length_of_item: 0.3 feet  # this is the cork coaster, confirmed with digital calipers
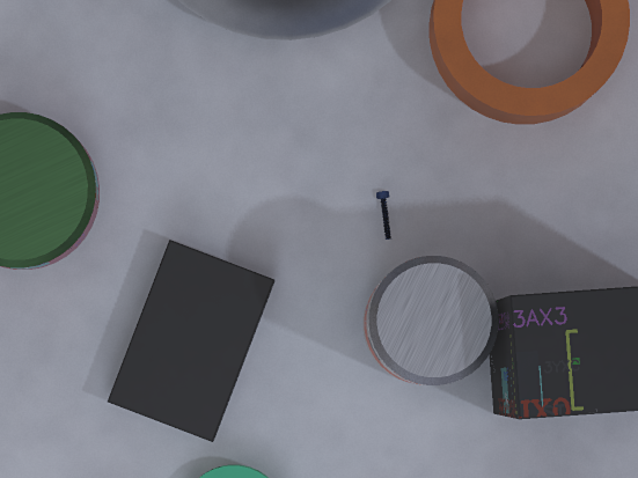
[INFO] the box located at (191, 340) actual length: 0.3 feet.
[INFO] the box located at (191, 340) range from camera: 4.4 feet.
